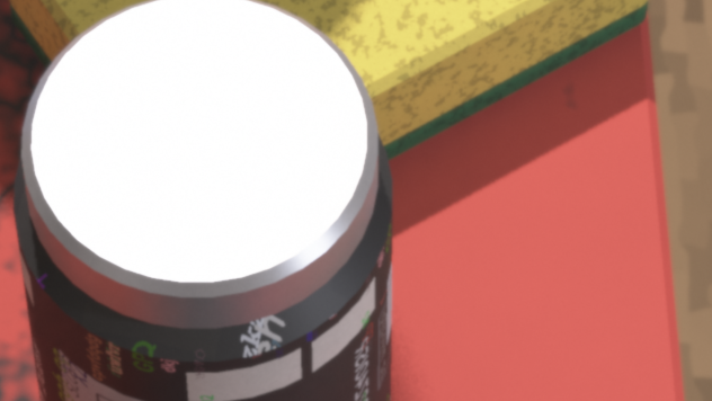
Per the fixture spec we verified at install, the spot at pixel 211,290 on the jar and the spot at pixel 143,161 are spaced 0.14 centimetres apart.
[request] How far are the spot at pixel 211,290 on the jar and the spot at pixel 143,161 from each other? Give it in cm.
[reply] That 0.14 centimetres doesn't fit this picture. I'd estimate 2.8 centimetres.
